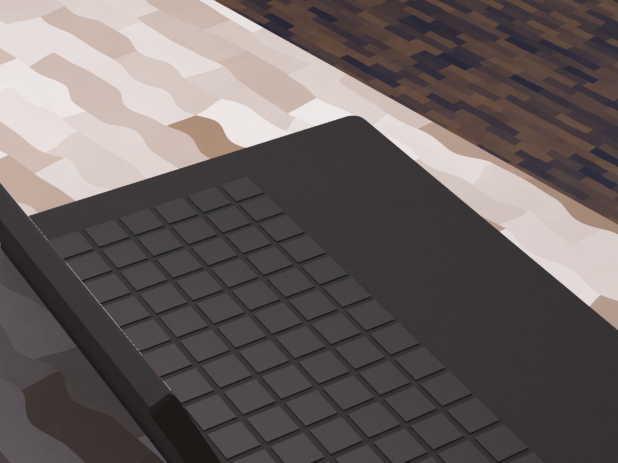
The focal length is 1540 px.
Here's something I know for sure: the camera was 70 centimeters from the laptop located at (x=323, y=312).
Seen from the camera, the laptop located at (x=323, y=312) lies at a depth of 70 centimeters.
